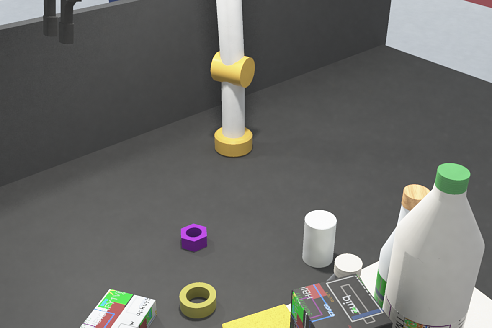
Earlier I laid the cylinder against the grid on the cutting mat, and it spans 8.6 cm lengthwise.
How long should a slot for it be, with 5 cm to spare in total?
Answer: 13.6 cm.
